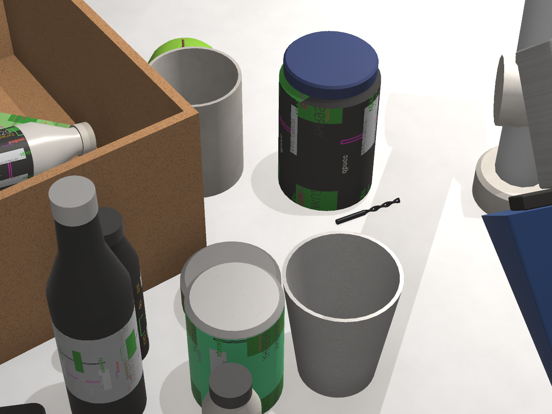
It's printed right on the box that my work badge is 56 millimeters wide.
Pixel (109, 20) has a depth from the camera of 1236 millimeters.
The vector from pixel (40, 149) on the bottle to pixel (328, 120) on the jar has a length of 256 millimeters.
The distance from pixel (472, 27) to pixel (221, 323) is 590 millimeters.
